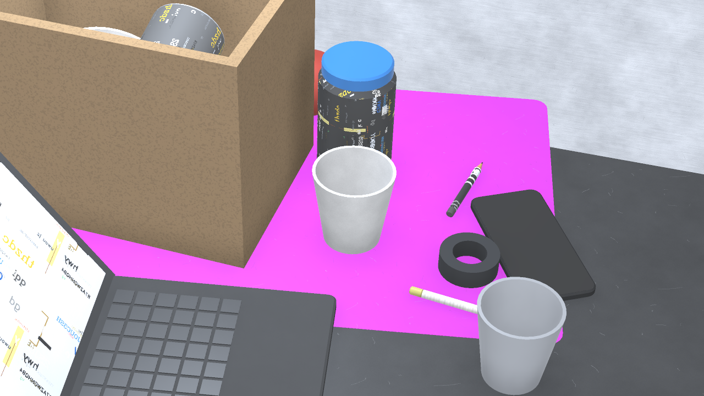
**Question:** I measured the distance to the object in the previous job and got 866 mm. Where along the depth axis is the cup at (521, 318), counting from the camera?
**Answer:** 1023 mm

